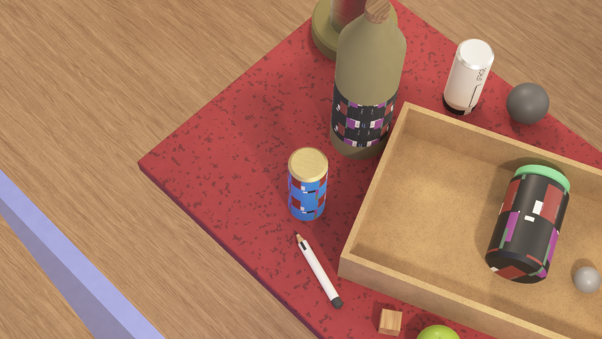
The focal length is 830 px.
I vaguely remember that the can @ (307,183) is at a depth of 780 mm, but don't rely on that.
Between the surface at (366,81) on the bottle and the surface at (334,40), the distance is 263 mm.
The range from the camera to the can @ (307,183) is 1087 mm.
